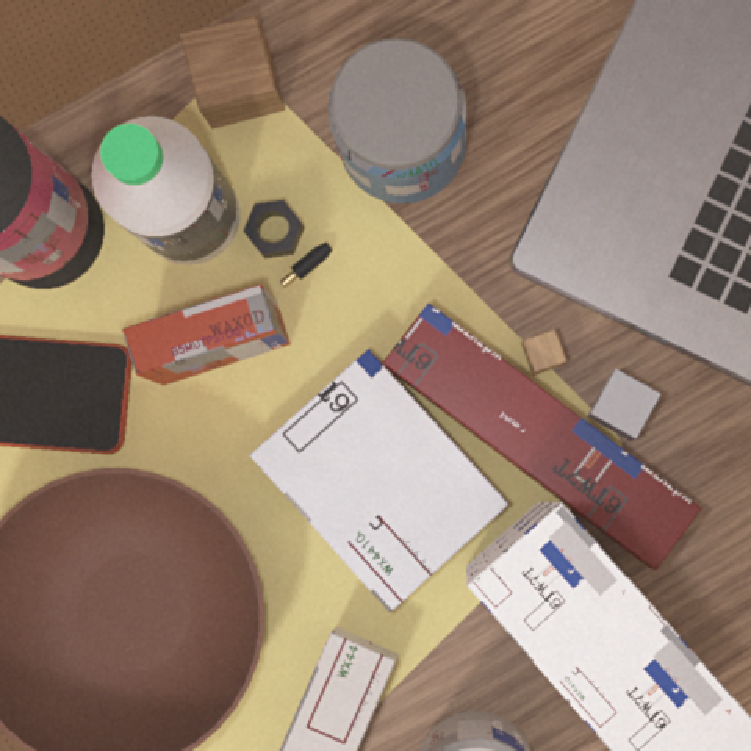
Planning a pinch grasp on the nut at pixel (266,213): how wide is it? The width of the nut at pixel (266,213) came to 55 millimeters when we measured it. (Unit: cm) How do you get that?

Physical span ≈ 5.5 cm (your figure)
So the width is 5.5 cm.
